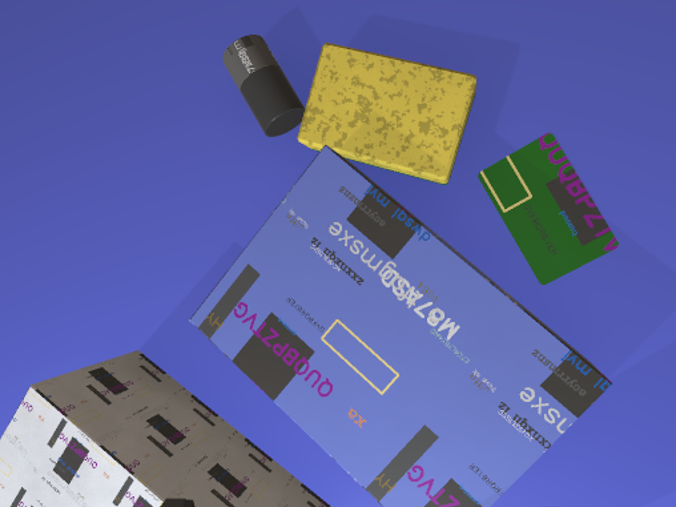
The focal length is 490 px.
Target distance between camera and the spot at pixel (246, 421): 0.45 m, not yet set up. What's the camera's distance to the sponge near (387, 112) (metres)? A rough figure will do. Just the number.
0.31
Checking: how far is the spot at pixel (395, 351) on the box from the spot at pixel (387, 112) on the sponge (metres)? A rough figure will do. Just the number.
0.15
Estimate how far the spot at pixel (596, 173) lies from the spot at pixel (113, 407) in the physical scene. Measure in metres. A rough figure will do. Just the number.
0.35
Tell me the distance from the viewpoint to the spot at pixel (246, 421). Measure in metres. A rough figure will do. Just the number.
0.37
